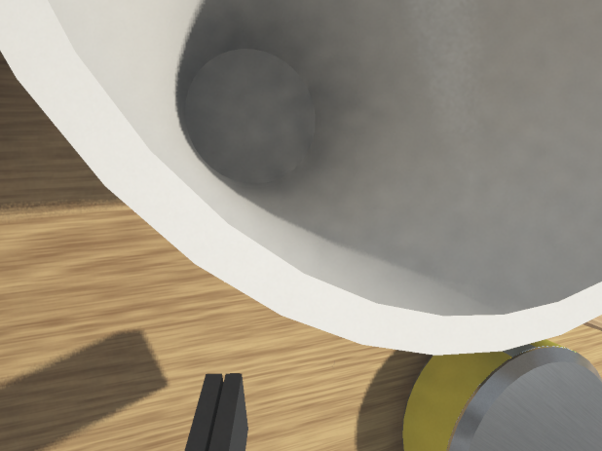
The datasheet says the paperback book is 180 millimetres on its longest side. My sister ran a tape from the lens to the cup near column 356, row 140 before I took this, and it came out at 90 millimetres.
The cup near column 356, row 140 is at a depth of 90 millimetres.
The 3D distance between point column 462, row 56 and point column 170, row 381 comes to 114 millimetres.
